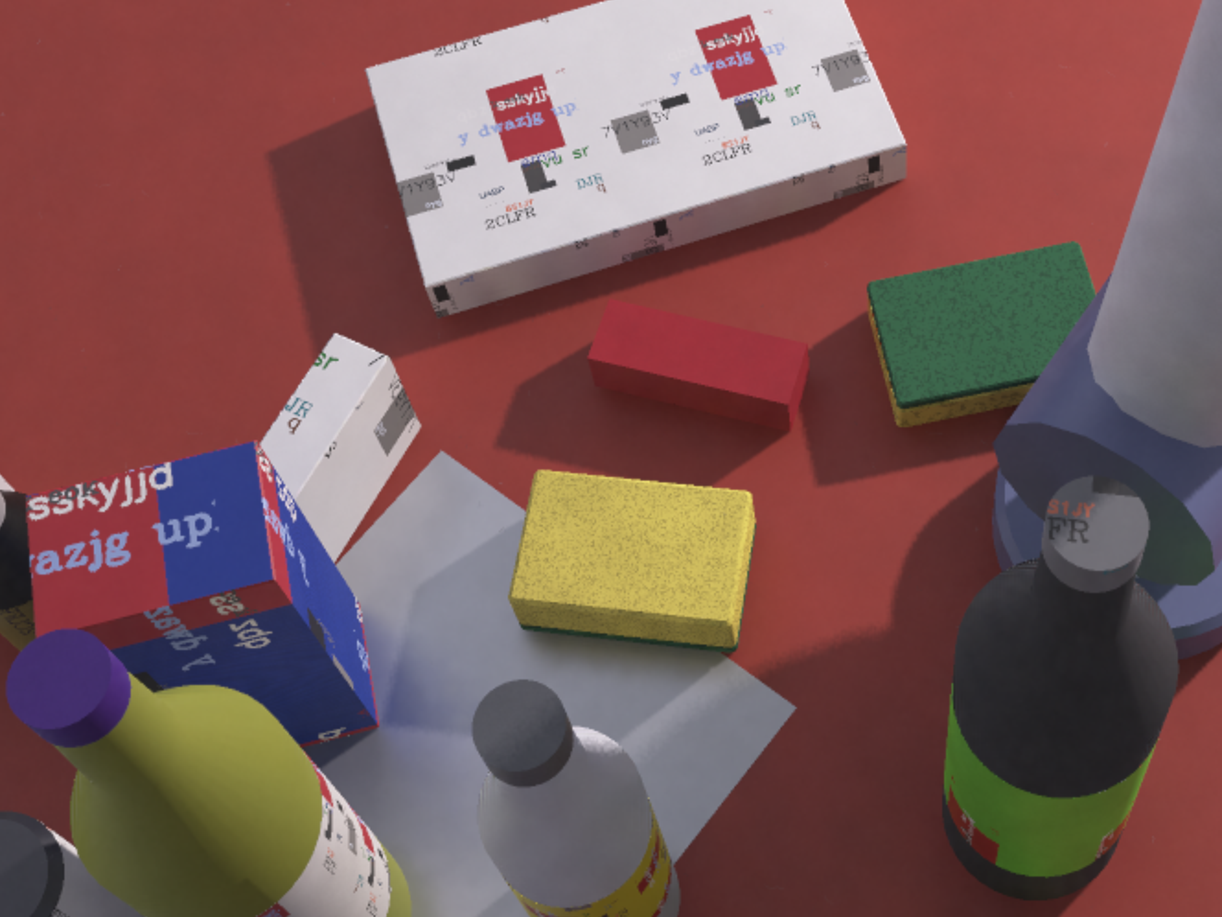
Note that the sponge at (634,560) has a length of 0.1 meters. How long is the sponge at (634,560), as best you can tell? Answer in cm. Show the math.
True size = 10.0 cm, as given
No estimate is needed, so the answer is 10.0 cm.
